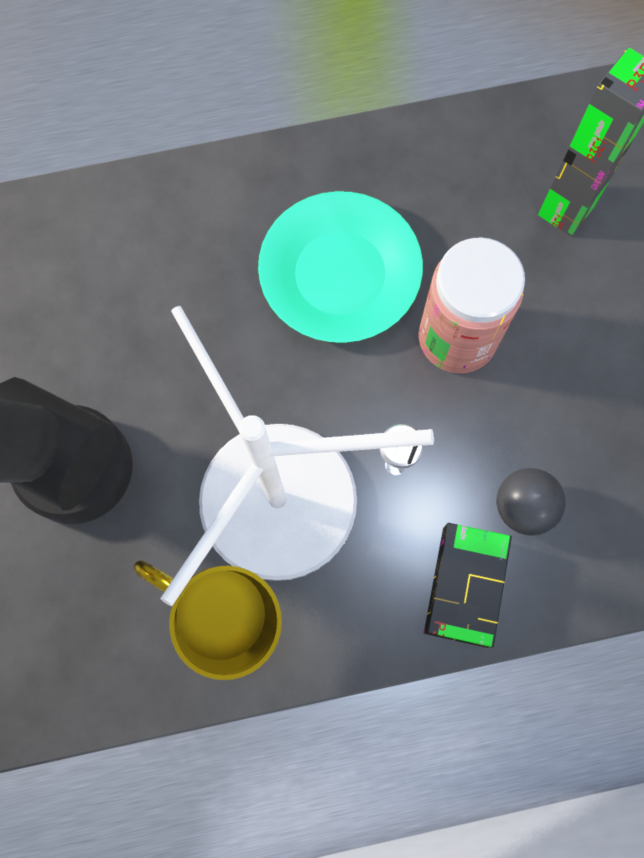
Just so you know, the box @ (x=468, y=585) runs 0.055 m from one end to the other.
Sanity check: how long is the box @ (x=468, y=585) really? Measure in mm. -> 55 mm.
